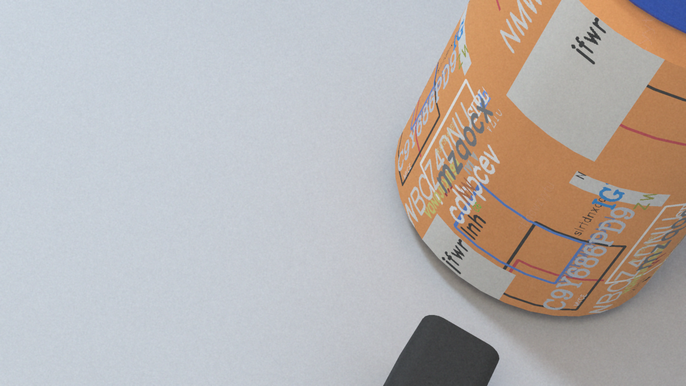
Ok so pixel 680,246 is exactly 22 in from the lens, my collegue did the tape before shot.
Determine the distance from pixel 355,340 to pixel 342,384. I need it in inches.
I get 0.7 in.
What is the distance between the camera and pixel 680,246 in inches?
You said it's 22 in.
